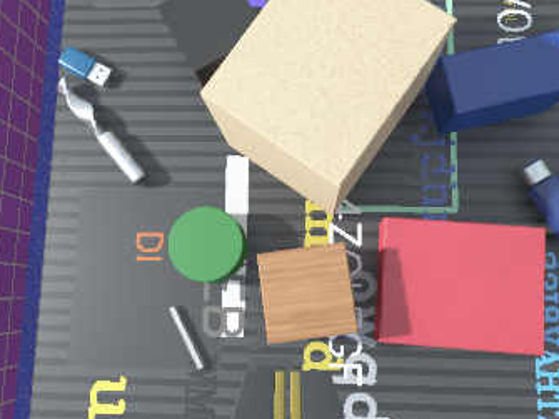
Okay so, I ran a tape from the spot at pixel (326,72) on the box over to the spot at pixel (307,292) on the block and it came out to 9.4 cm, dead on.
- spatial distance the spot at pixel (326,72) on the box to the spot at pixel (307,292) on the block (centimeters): 9.4
